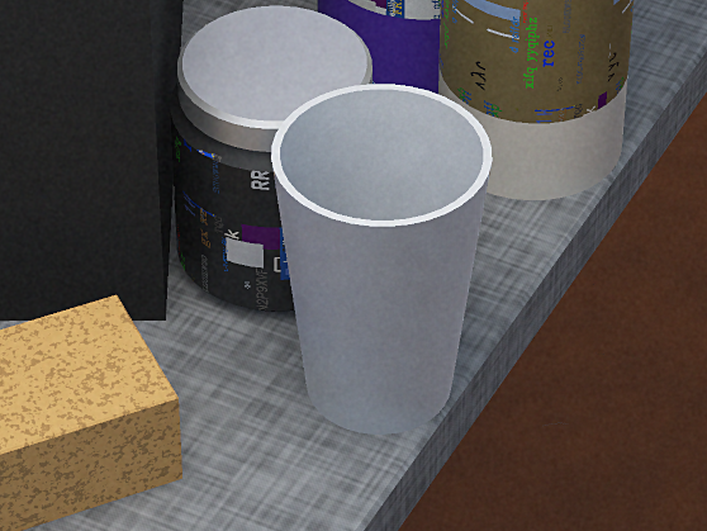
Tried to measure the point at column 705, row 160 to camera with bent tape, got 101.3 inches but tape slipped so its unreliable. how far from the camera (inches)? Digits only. 105.8
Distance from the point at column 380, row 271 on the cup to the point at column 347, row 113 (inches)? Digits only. 2.8
